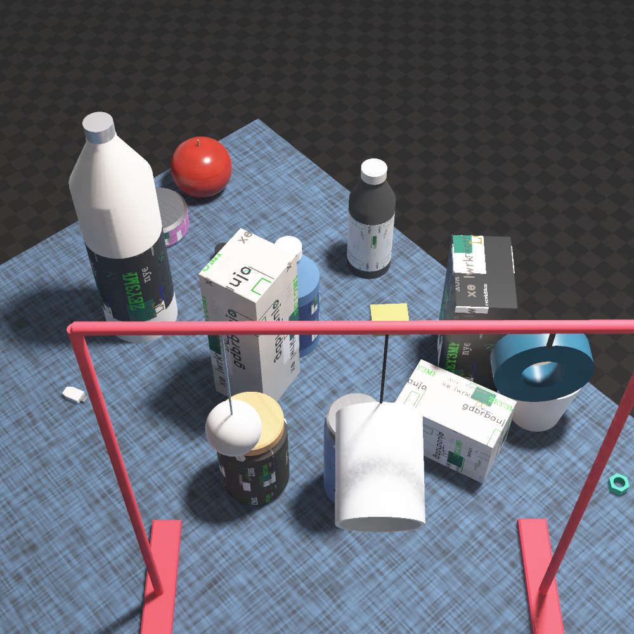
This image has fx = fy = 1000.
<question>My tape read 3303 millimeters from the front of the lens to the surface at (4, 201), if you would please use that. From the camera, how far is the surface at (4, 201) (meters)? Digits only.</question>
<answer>3.303</answer>
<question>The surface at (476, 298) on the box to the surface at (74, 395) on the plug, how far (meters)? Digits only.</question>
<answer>0.642</answer>
